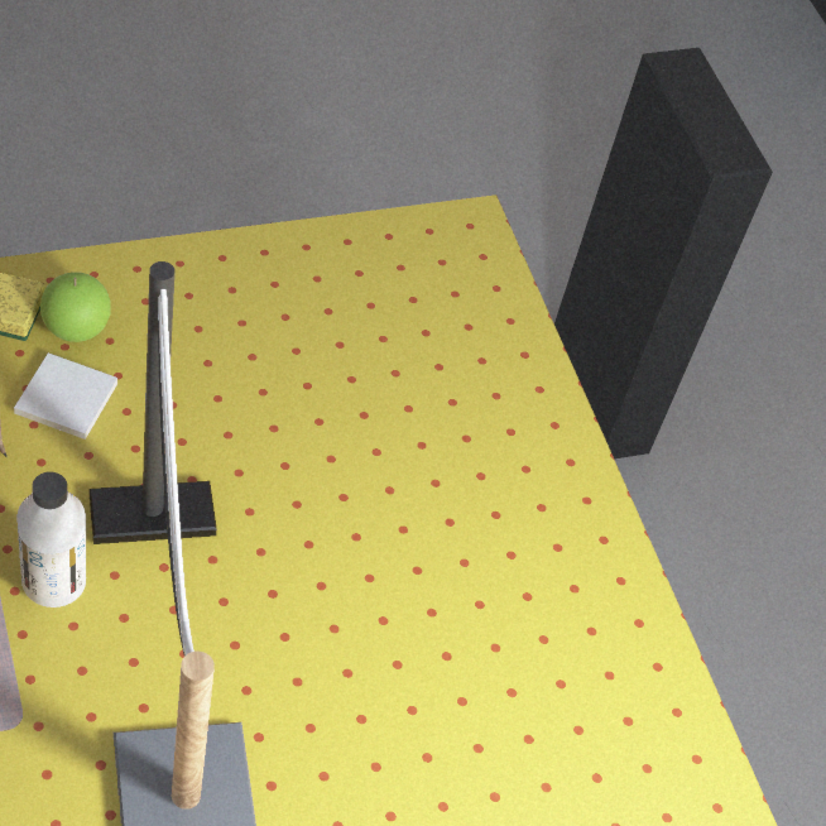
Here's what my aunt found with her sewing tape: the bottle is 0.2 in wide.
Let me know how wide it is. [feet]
0.2 in can't be right. It looks like about 0.2ft.
